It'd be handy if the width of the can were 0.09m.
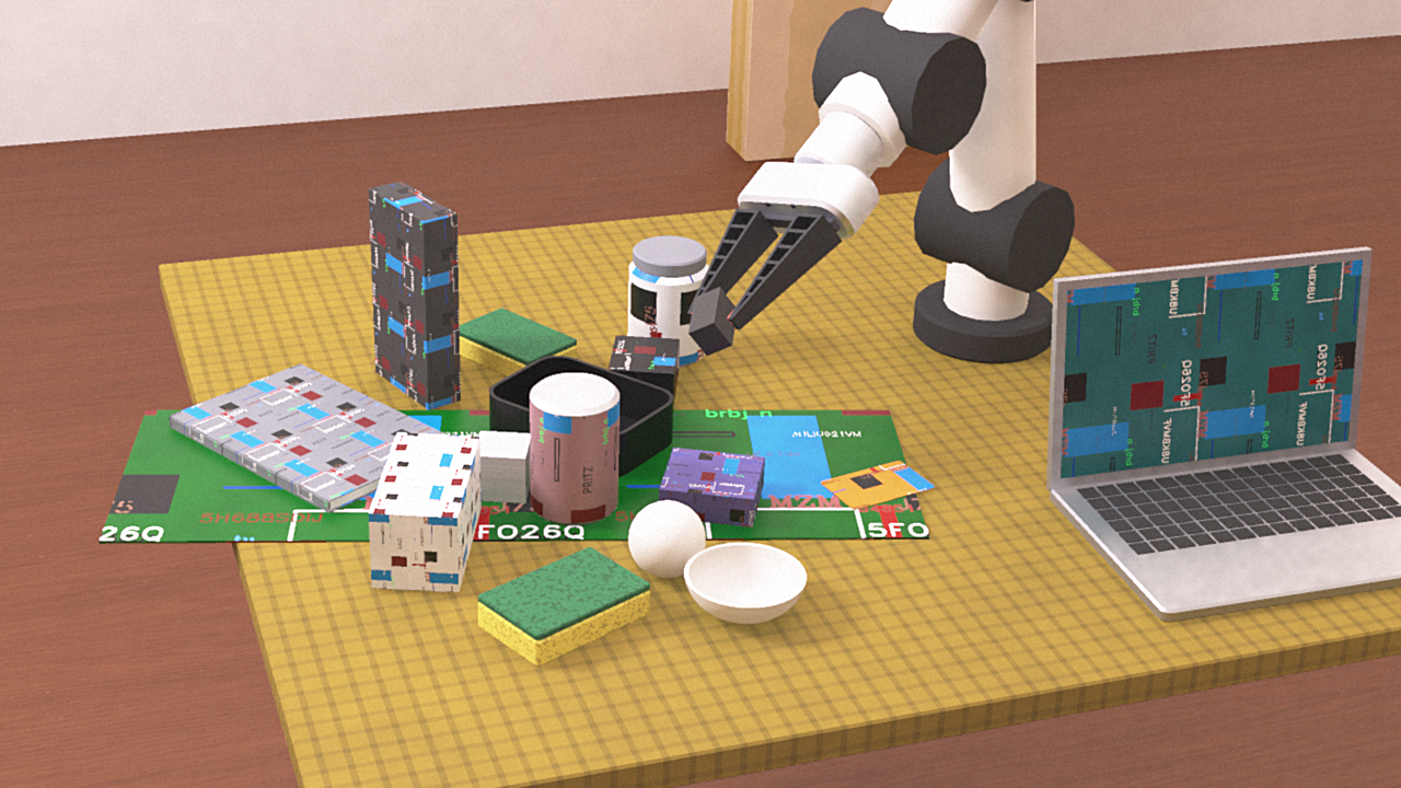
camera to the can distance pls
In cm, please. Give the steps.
True size: about 7.2 cm
Endpoints: (530, 449), (617, 449)
Size in pixels = 617 - 530 = 87 px
Focal length: about 2110 px
Distance from the camera = focal length * true size / size in pixels = 2110 * 7.2 / 87 = 174.6 cm
